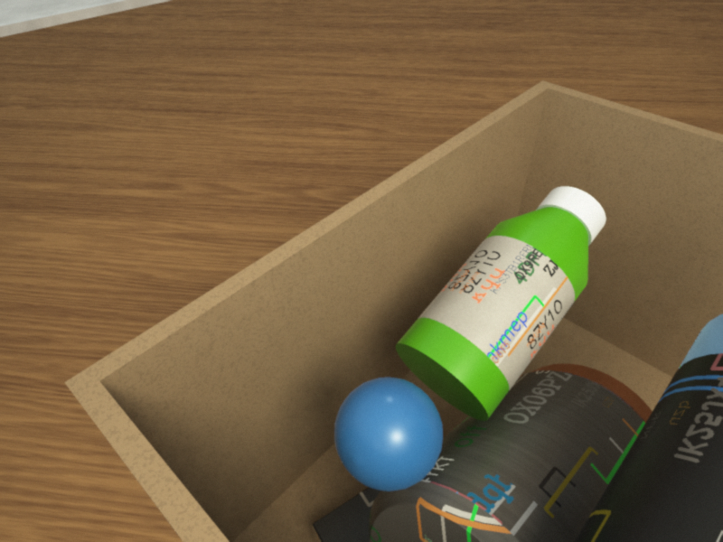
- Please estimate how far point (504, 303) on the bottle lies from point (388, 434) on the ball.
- 75 millimetres.
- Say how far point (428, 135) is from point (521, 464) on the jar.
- 483 millimetres.
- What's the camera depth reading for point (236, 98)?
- 695 millimetres.
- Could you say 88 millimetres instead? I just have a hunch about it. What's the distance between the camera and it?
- 695 millimetres.
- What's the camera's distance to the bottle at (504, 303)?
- 206 millimetres.
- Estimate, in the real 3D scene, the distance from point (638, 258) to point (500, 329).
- 174 millimetres.
